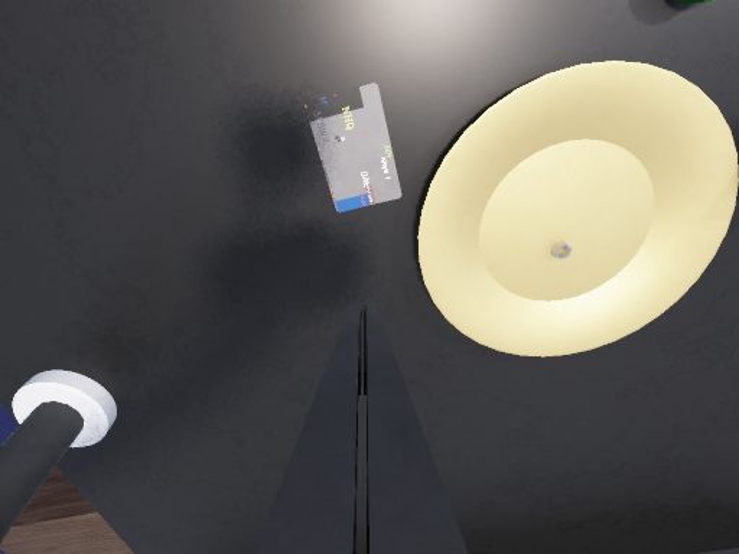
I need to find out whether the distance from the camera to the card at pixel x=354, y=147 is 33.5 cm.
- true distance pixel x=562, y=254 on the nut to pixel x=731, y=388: 26.7 cm
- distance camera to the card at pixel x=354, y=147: 31.4 cm
